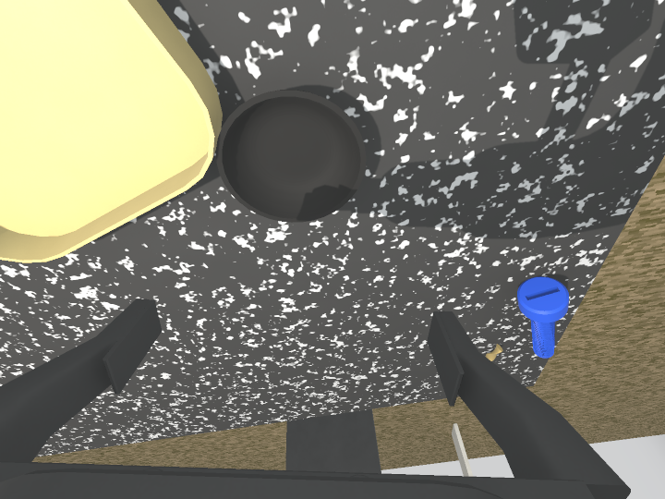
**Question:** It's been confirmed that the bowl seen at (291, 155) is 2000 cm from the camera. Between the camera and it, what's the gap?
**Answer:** I think there's been a mix-up: it looks like 19.9 cm, not 2000 cm.

